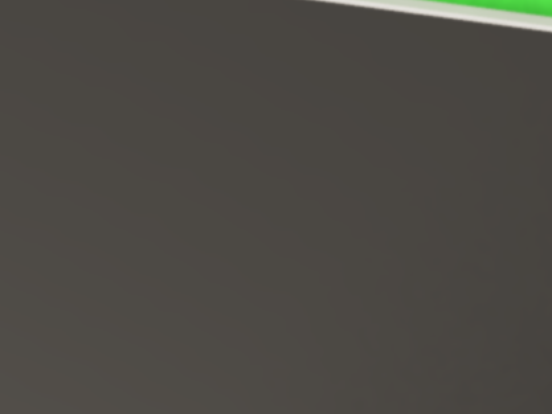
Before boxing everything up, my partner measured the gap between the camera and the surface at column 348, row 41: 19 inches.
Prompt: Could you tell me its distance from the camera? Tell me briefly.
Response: The surface at column 348, row 41 has a depth from the camera of 19 inches.

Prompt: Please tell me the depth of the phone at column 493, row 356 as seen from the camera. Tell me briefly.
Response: The range from the camera to the phone at column 493, row 356 is 19 inches.

